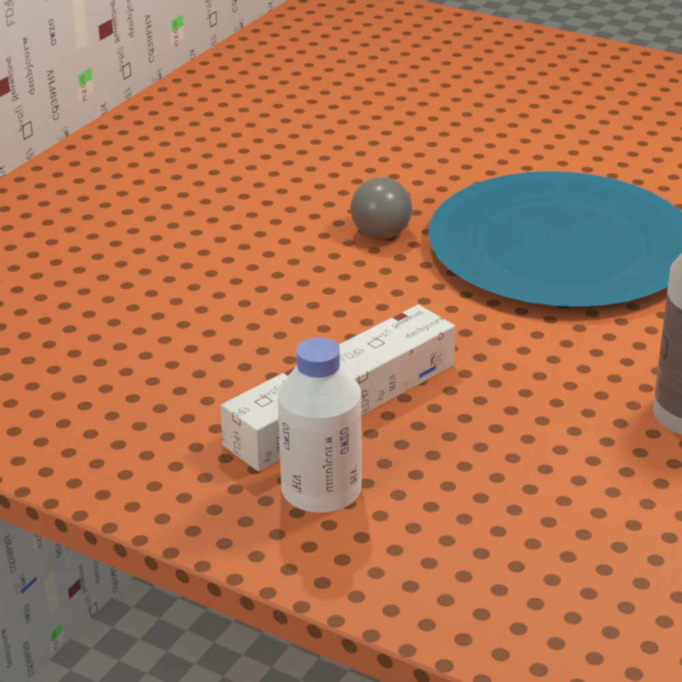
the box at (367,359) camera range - 119.6 cm
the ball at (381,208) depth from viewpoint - 138.8 cm
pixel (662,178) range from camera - 151.7 cm
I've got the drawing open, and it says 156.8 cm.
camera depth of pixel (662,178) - 156.8 cm
